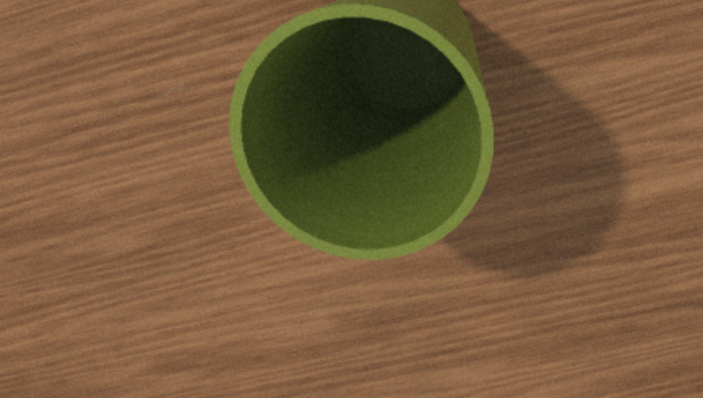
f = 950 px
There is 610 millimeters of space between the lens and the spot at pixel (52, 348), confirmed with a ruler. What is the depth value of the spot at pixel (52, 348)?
610 millimeters

